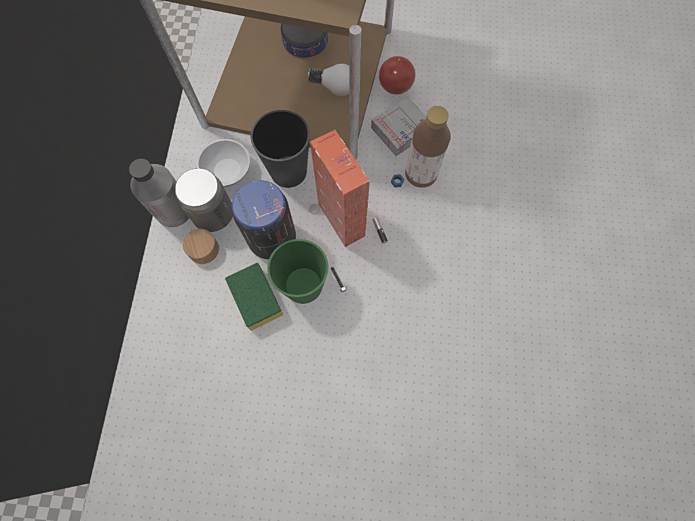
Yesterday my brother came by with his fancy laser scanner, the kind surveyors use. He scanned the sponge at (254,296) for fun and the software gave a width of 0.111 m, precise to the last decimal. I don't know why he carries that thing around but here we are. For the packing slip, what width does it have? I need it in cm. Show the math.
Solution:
Physical span = 11.1 cm, as given
So the width is 11.1 cm.
